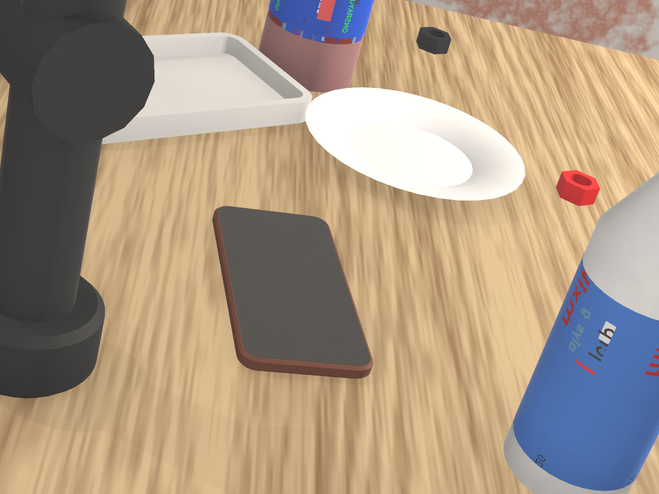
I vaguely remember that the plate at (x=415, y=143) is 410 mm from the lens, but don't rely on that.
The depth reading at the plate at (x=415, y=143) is 855 mm.
